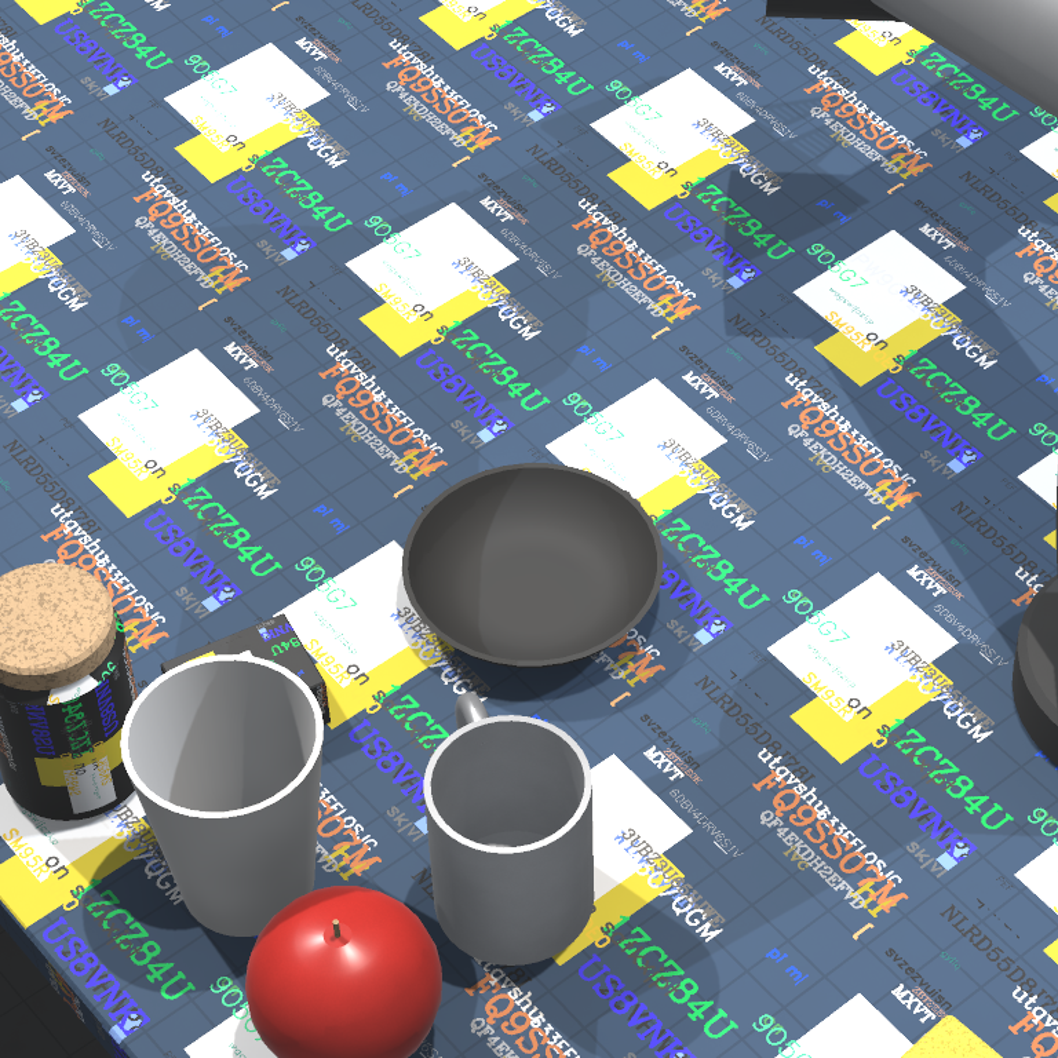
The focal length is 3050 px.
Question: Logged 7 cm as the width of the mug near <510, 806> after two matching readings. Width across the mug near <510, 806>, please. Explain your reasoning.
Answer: Physical span = 7.0 cm, as given
So the width is 7.0 cm.
